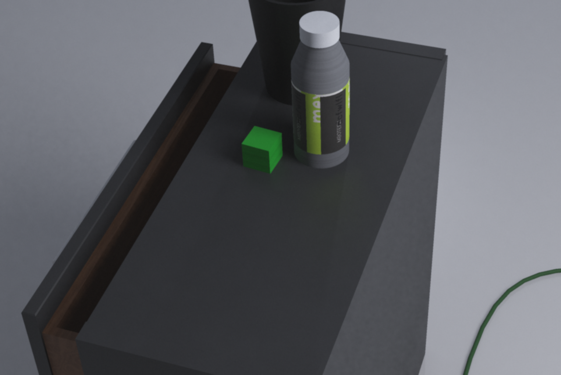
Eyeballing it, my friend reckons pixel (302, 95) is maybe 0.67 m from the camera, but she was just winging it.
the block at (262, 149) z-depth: 0.901 m
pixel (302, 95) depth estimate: 0.873 m
